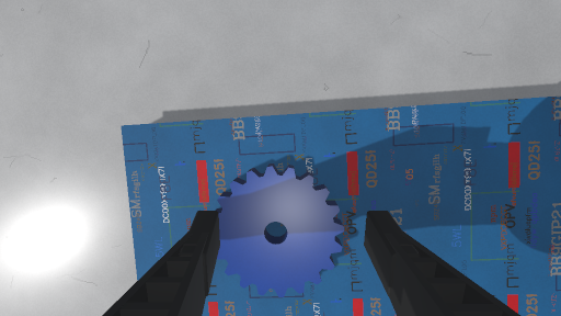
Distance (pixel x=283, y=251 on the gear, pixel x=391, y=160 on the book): 61 mm.
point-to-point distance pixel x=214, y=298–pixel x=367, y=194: 86 mm.
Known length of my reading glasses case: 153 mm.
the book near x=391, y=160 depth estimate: 158 mm.
